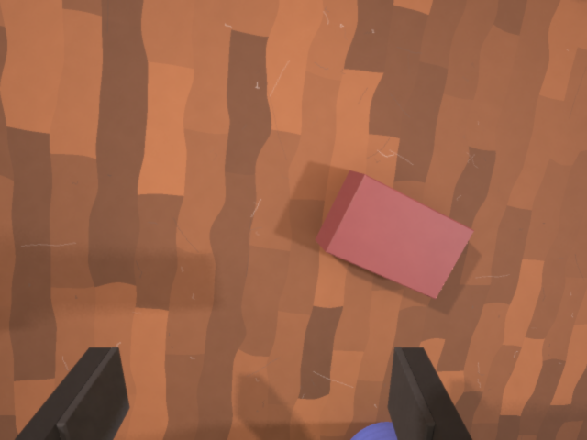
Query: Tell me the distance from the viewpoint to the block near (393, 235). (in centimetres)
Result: 14.5cm
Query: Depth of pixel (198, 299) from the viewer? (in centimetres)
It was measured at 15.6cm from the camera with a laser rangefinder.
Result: 15.6cm
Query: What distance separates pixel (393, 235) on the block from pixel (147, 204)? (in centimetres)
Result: 10cm
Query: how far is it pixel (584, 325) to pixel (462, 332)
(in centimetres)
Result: 7.6cm
